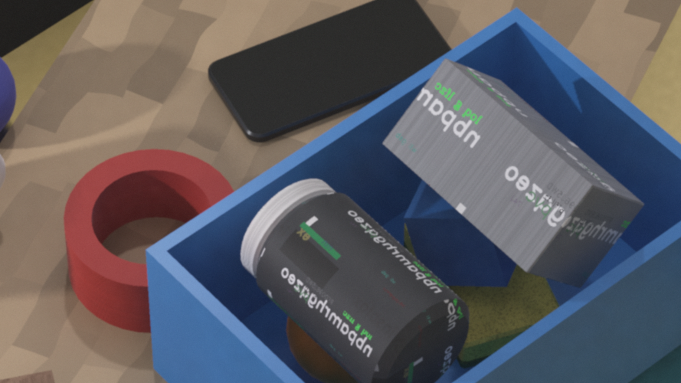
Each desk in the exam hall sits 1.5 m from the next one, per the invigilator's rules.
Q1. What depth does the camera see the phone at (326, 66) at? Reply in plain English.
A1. About 2.24 m from the camera.

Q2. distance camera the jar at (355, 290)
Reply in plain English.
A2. It's roughly 1.95 m from the lens.

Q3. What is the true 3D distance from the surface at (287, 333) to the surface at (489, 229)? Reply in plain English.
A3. Approximately 0.15 m.

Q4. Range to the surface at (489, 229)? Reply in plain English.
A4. Close to 1.99 m.

